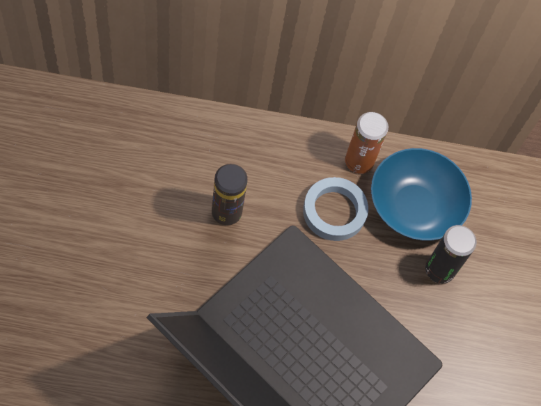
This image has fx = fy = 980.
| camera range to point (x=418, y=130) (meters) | 2.4 |
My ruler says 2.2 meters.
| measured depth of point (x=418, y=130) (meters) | 2.2 |
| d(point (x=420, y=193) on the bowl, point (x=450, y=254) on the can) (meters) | 0.2 |
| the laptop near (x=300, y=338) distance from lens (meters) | 1.5 |
